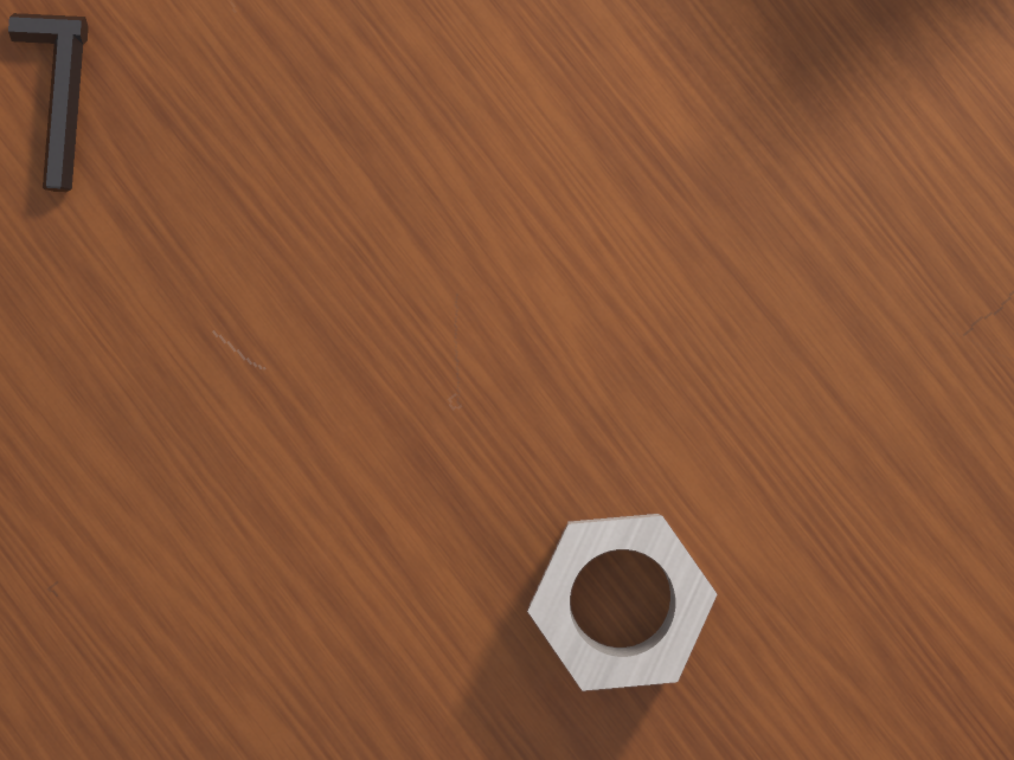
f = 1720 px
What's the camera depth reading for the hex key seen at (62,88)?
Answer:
about 13.9 inches
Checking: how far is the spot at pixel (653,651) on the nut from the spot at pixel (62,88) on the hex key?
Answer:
about 6.5 inches
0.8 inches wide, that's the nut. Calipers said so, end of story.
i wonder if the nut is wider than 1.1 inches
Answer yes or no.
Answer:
no
